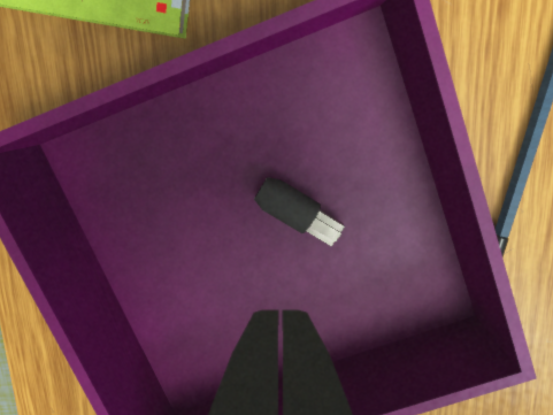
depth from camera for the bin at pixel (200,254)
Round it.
The camera sees the bin at pixel (200,254) at a depth of 10 inches.

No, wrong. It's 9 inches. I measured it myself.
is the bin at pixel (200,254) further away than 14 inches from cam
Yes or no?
no

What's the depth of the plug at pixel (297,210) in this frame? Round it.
In camera coordinates, the plug at pixel (297,210) has a depth of 8 inches.

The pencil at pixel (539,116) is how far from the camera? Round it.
The pencil at pixel (539,116) sits 8 inches from the camera.

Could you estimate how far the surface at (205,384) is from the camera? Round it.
Seen from the camera, the surface at (205,384) lies at a depth of 10 inches.

